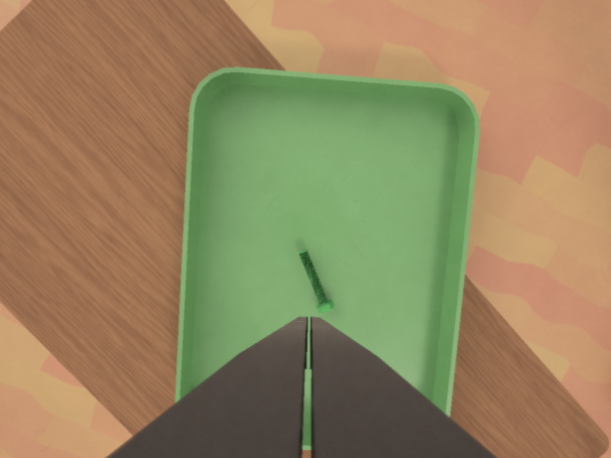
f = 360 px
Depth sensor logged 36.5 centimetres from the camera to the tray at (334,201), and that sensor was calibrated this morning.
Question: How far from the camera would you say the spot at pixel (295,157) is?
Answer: 36.1 centimetres

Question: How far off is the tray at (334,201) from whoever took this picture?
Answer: 36.5 centimetres

